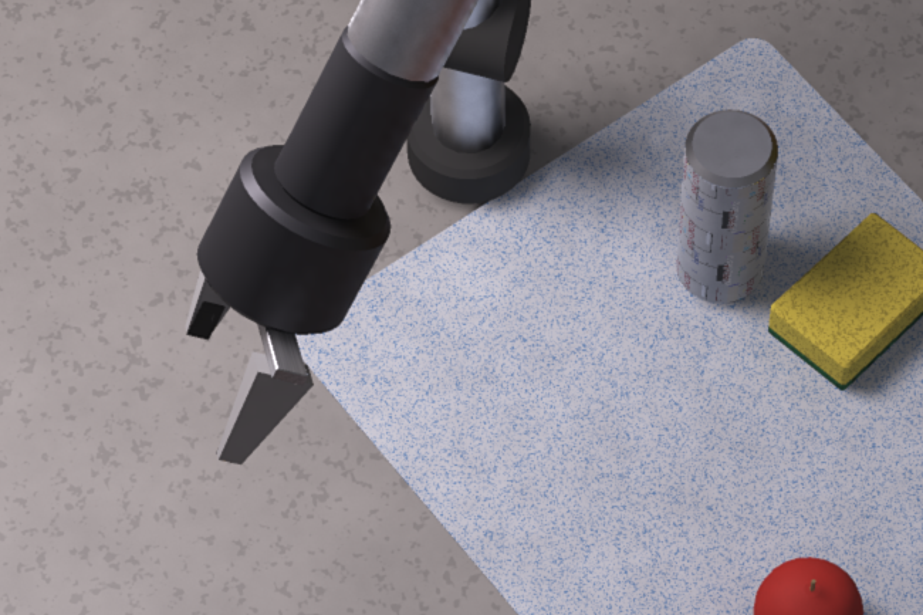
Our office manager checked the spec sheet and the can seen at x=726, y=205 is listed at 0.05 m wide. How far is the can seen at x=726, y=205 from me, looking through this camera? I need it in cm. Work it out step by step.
Actual size ~ 5.0 cm (from the question)
Opposite edges: (680, 202), (770, 210)
Apparent size = sqrt((770 - 680)**2 + (210 - 202)**2) = 90 px
Focal length ~ 3420 px
Depth = focal length * actual size / apparent size = 3420 * 5.0 / 90 = 190.0 cm
